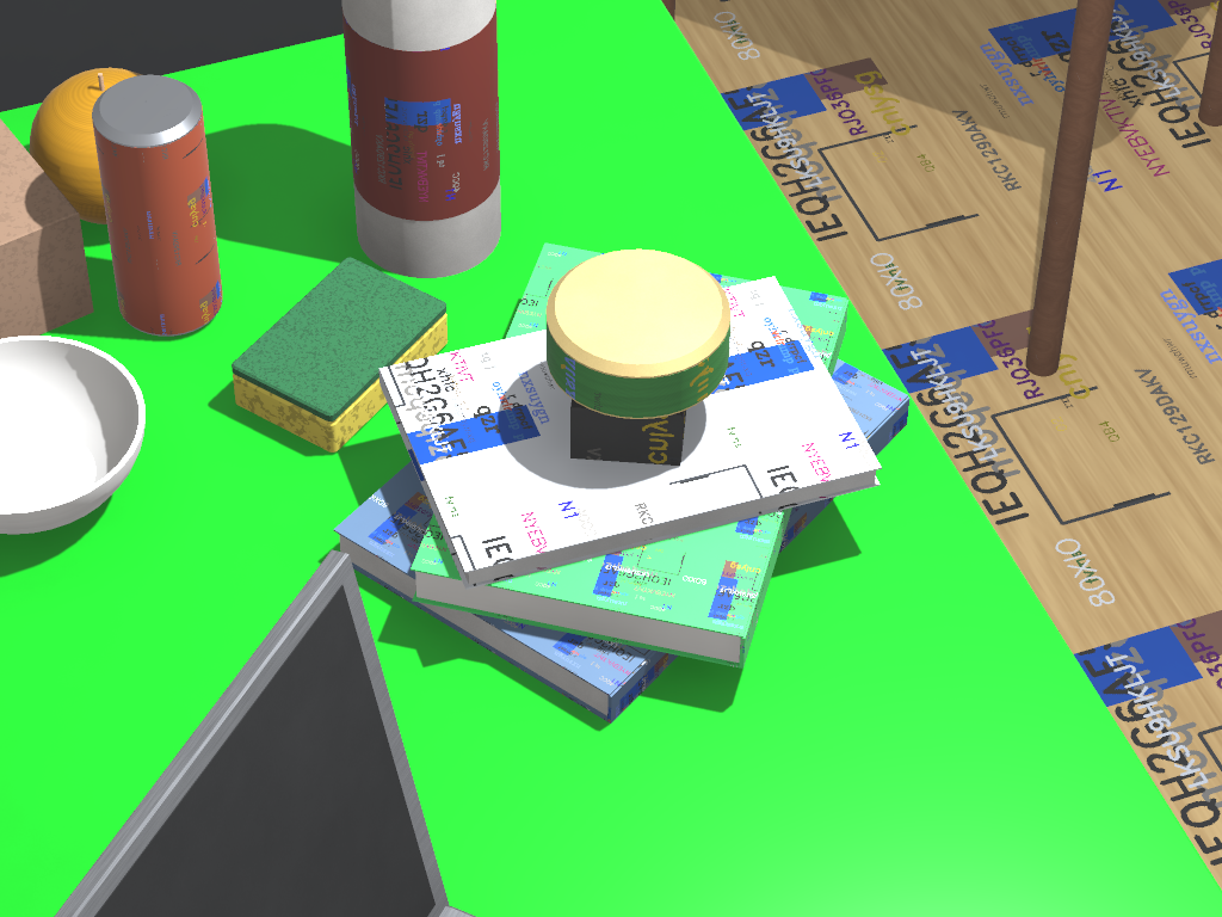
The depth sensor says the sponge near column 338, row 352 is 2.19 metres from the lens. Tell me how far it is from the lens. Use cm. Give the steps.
Distance = 219.0 cm (from the question)
So the depth is 219.0 cm.
